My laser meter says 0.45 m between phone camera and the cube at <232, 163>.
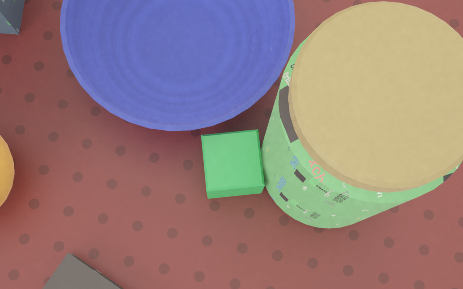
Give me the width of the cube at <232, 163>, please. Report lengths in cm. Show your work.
Depth ≈ 45.0 cm (your figure)
Edge pixels: (204, 166), (261, 161)
Size in pixels = sqrt((261 - 204)^2 + (166 - 161)^2) = 57 px
Focal length ≈ 590 px
Physical size = depth * size in pixels / focal length = 45.0 * 57 / 590 = 4.3 cm
